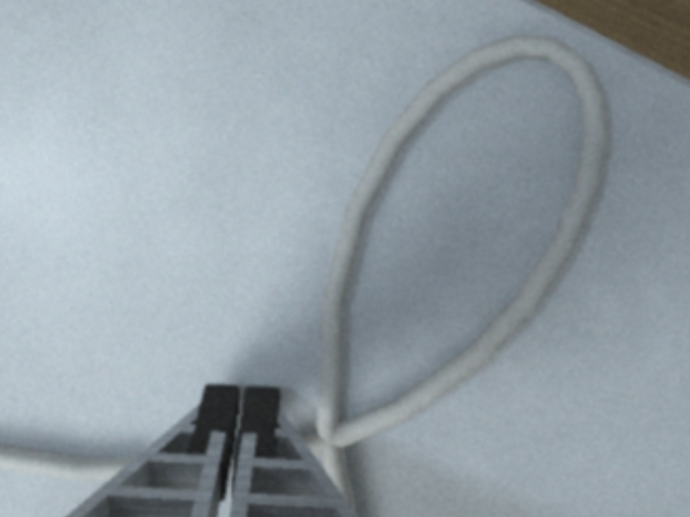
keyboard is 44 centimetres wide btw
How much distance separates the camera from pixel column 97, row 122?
The camera is 16.4 centimetres from pixel column 97, row 122.

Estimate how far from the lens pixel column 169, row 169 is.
Somewhere near 16.2 centimetres.

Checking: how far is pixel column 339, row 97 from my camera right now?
That's 16 centimetres.

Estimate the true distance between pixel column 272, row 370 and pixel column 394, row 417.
That's roughly 2.6 centimetres.

